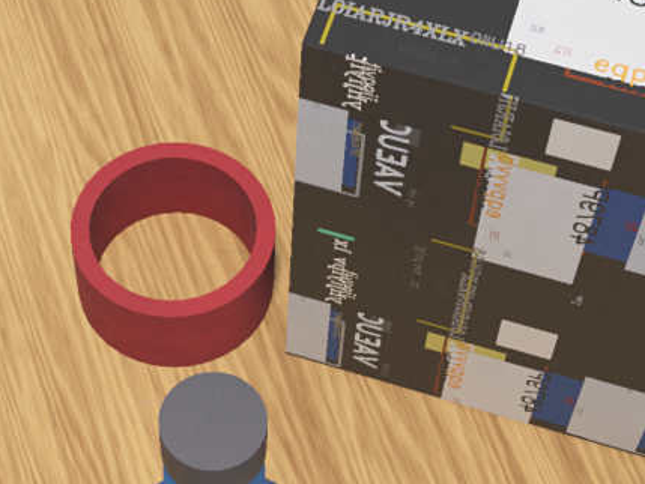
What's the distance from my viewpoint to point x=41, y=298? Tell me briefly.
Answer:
Close to 34 inches.
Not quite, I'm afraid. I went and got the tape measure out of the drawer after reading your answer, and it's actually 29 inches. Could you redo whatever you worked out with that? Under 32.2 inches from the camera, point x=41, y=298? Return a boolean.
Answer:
true
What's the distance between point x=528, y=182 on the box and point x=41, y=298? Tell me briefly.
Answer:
Straight line: 9.4 inches.
